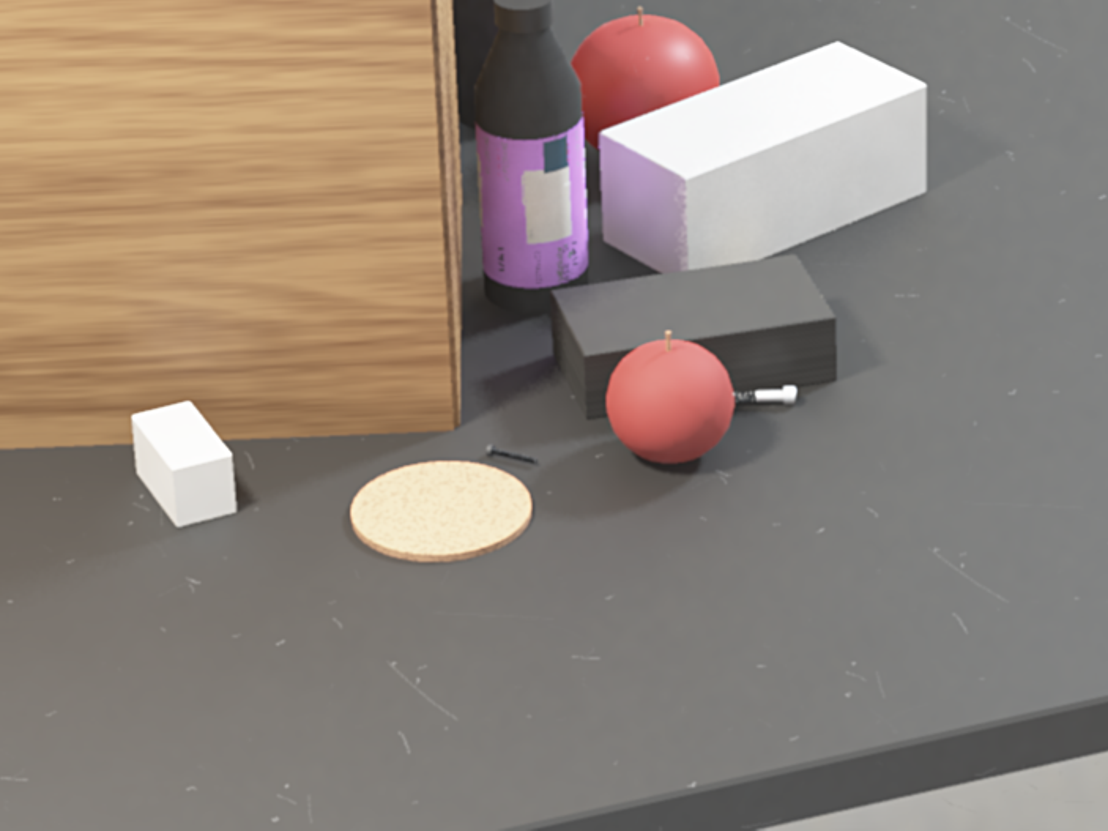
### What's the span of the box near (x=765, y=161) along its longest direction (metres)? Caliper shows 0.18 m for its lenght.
0.18 m.

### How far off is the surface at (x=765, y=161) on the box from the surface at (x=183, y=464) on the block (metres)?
I get 0.37 m.

